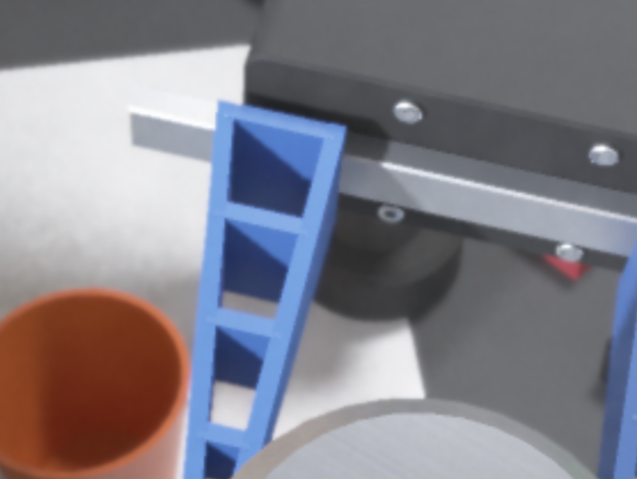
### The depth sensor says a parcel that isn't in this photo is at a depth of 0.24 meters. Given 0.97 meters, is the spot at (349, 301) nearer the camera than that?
Yep

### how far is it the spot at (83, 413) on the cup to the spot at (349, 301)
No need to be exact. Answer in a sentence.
The Euclidean distance from the spot at (83, 413) on the cup to the spot at (349, 301) measures 0.13 meters.

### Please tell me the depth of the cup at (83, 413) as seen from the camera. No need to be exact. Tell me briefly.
The depth at the cup at (83, 413) is 0.68 meters.

